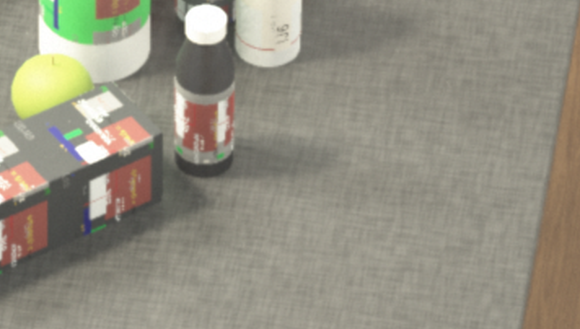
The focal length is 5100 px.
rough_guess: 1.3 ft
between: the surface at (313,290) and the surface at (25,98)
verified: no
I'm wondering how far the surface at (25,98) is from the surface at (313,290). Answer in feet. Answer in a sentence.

The distance is about 0.9 ft.

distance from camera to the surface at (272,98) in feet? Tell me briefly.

Estimated at 13.3 ft.

